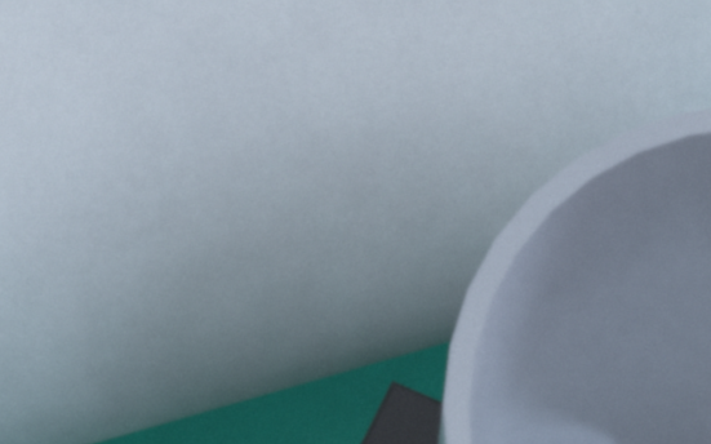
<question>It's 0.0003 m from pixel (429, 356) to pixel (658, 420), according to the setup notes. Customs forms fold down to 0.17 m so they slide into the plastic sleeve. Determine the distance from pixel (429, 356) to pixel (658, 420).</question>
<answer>It looks closer to 0.087 m, so I'd double-check that 0.0003 m.</answer>
